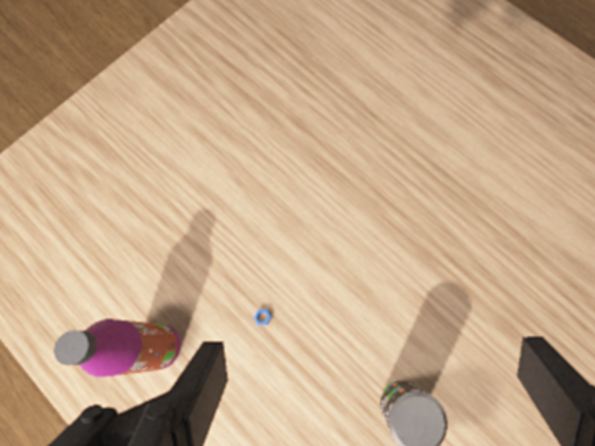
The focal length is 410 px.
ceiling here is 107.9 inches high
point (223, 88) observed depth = 25.2 inches
